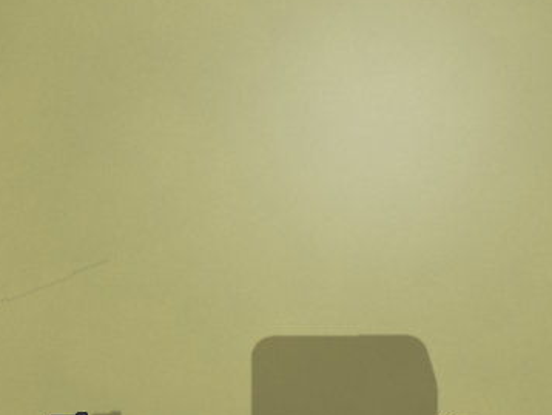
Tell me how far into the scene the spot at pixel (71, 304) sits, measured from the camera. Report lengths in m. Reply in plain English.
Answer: Roughly 0.129 m.
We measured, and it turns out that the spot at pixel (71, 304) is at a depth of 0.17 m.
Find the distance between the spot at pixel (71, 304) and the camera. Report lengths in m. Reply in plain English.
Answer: Using the given value, 0.17 m.
